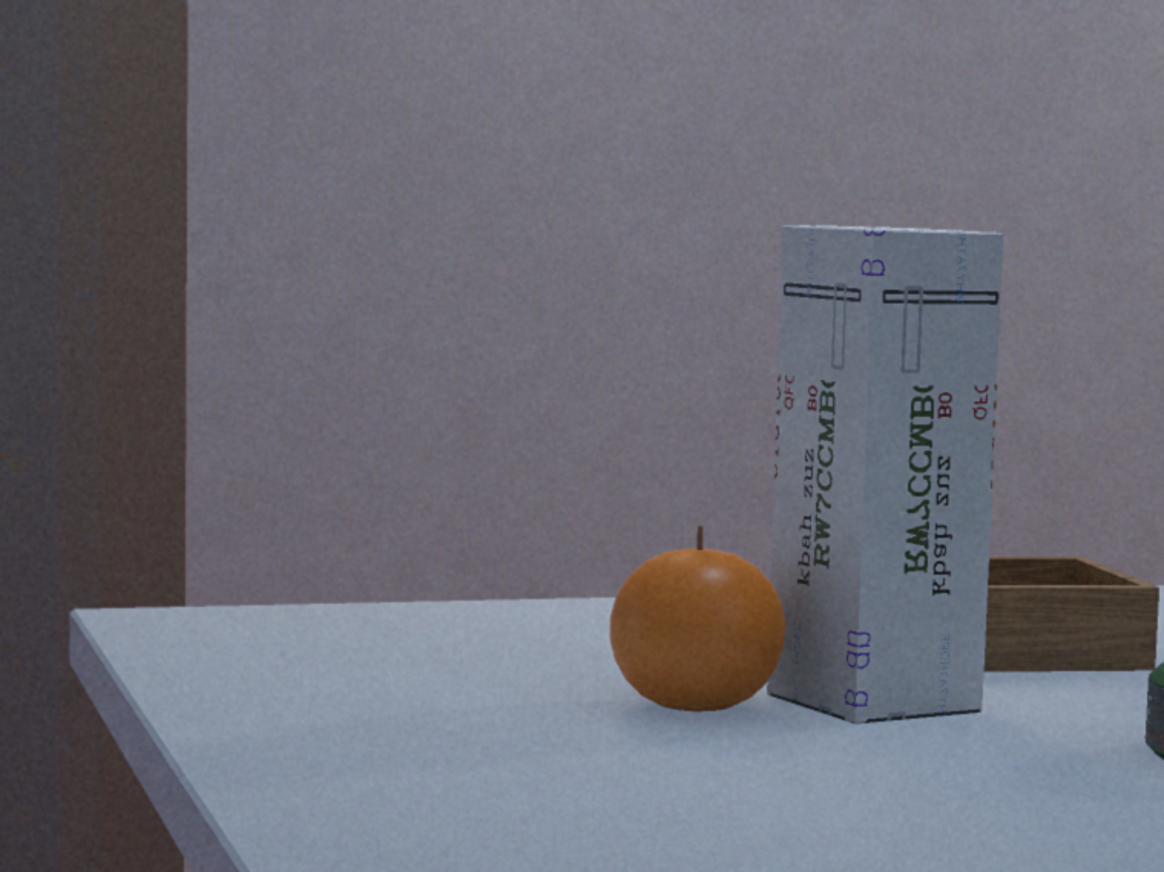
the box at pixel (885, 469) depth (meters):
1.101
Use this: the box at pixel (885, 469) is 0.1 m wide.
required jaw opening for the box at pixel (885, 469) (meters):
0.1
